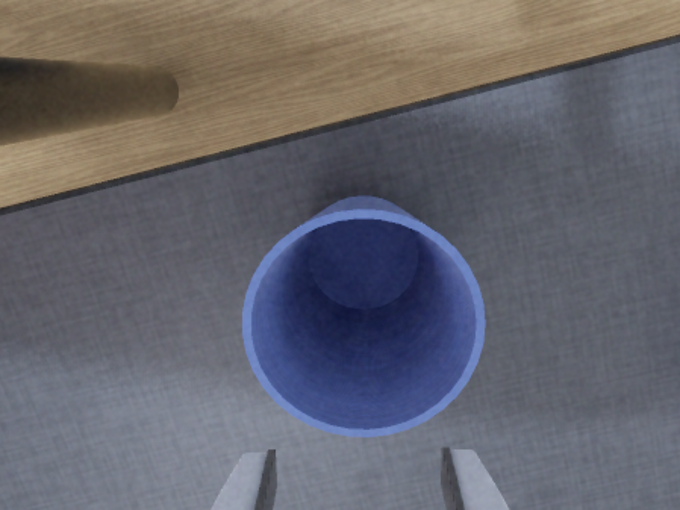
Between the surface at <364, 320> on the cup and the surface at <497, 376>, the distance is 7.7 cm.
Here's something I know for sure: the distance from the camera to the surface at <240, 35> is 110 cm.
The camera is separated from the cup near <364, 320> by 28.4 cm.
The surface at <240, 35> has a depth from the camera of 110 cm.
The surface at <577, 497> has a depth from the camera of 31.9 cm.
